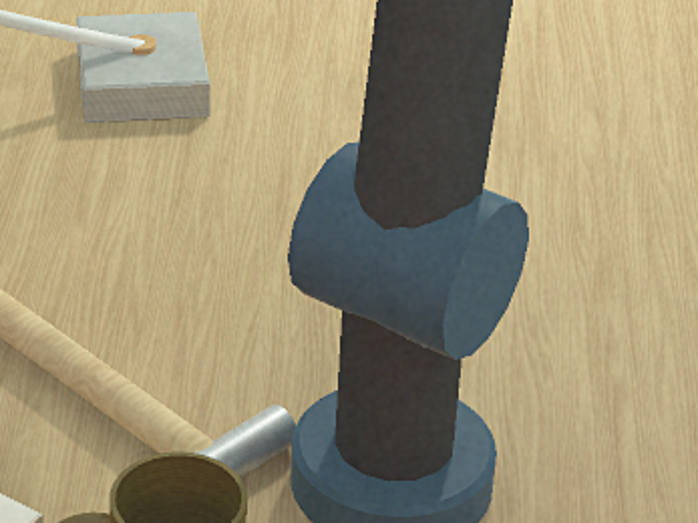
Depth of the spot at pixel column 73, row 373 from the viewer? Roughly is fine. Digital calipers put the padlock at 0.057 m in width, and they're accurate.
~1.3 m

